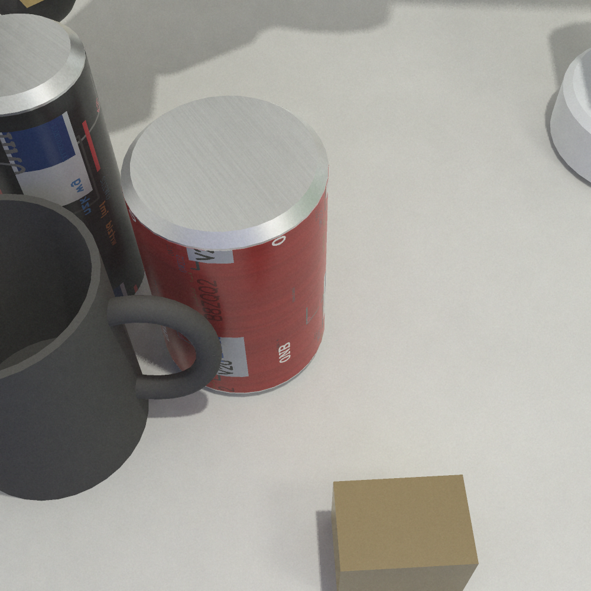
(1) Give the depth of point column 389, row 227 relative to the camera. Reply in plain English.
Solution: I'd say 40.4 cm.
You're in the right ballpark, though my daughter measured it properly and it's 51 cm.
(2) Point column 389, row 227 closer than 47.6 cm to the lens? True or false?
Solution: False.
